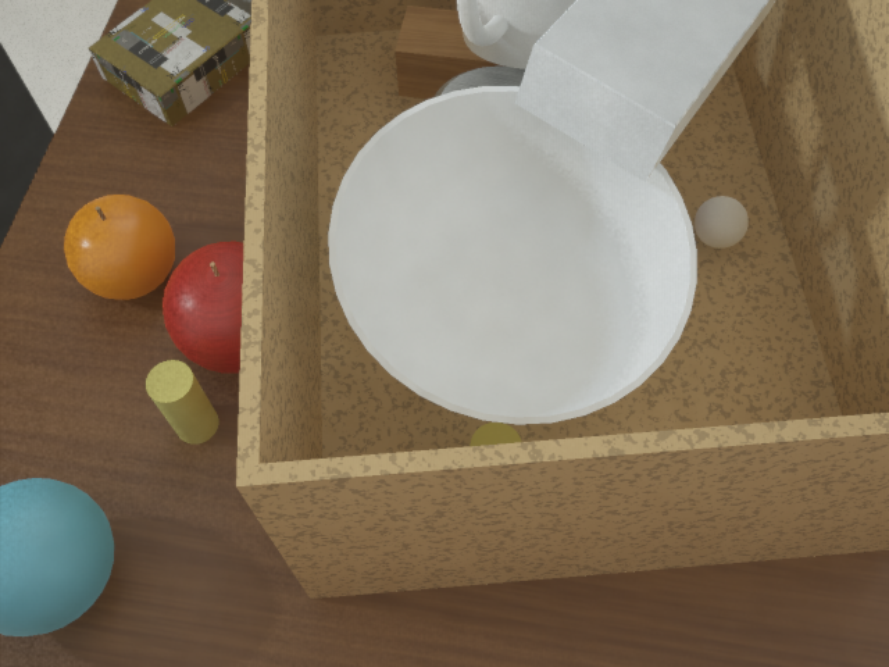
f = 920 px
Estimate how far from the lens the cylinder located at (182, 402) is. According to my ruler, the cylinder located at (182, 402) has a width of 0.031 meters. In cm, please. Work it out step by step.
Actual size ≈ 3.1 cm (from the question)
Edges: (165, 414), (201, 389)
Apparent size = √((201 − 165)² + (414 − 389)²) = 44 px
Depth = focal length × actual size ÷ apparent size = 920 × 3.1 ÷ 44 = 64.8 cm
